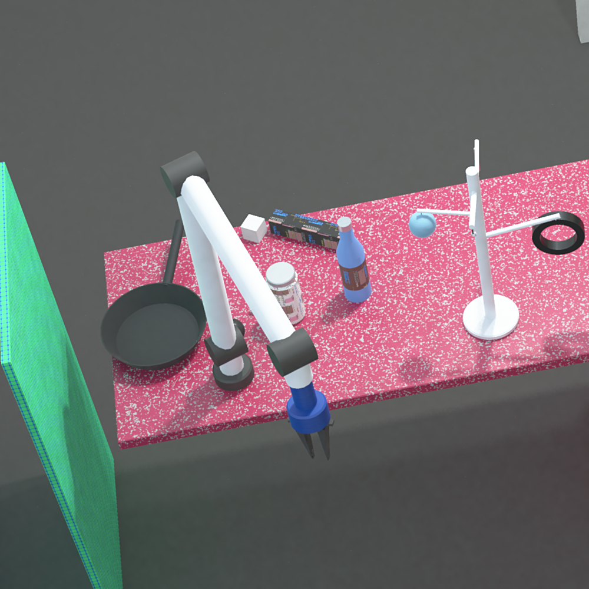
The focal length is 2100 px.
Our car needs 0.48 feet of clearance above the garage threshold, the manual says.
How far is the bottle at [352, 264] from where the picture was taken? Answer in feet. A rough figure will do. about 15 feet
